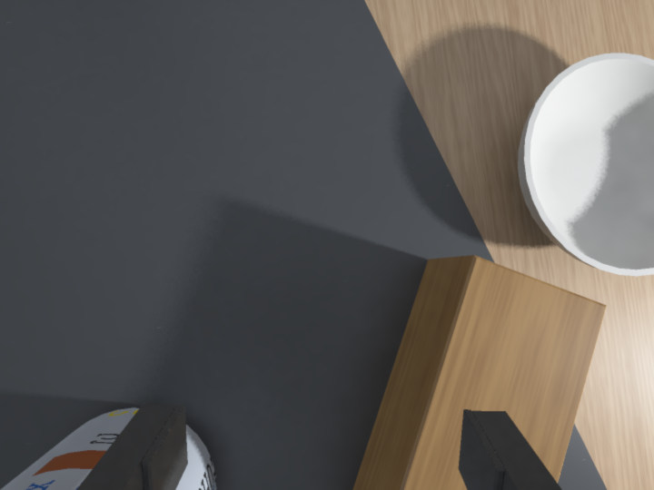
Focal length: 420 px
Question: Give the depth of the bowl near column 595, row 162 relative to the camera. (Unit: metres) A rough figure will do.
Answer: 0.23 m

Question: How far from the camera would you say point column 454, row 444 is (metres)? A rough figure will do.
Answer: 0.16 m

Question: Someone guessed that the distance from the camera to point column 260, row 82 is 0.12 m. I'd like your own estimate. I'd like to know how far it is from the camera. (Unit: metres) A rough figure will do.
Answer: 0.21 m

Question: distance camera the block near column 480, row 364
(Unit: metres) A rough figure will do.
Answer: 0.16 m

